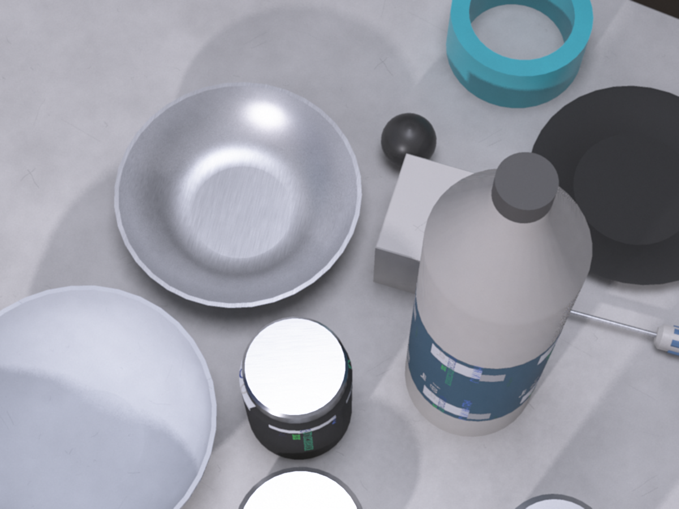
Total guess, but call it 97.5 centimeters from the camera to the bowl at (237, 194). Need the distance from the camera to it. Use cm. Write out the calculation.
Physical size ≈ 16.9 cm
Endpoints: (114, 194), (361, 194)
Size in the image = 361 - 114 = 247 px
Focal length ≈ 1360 px
Distance = focal length · physical size / size in the image = 1360 · 16.9 / 247 = 93.1 cm
